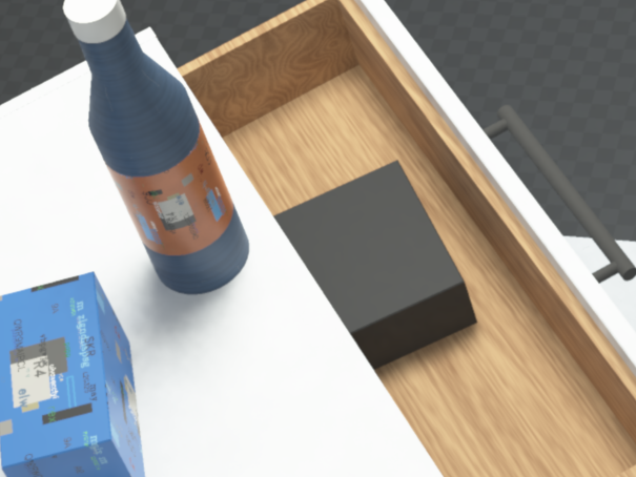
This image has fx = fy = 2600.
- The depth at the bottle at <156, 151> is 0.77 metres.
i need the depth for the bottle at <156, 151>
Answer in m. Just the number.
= 0.77
